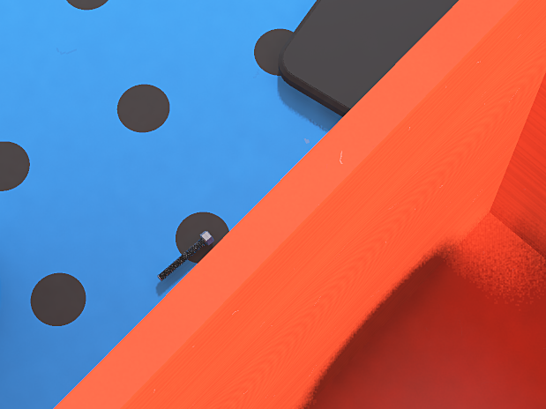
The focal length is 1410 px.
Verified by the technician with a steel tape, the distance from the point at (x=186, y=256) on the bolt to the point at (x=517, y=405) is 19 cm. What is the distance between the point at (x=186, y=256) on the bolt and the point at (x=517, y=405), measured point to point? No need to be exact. Taking depth into account, the point at (x=186, y=256) on the bolt and the point at (x=517, y=405) are 19 cm apart.
